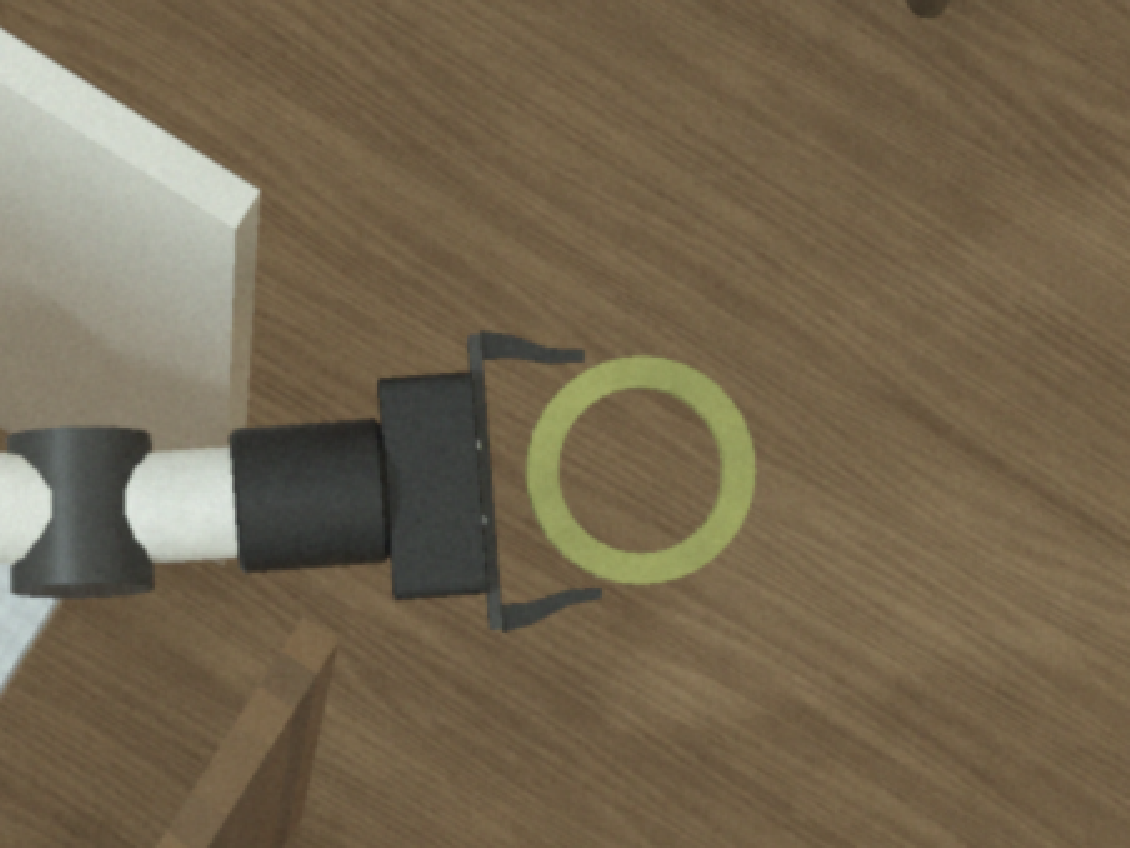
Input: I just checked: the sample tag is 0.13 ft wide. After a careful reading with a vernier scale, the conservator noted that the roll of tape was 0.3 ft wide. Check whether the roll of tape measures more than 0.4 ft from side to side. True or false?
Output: False
